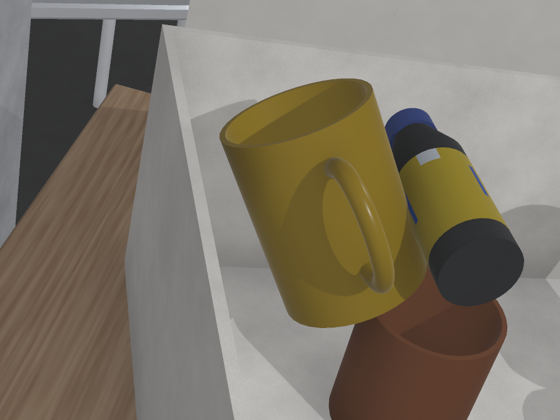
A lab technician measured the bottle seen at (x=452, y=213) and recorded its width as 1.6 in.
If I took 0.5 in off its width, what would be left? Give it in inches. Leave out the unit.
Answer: 1.1
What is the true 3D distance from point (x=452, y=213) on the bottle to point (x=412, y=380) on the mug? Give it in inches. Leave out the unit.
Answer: 3.5
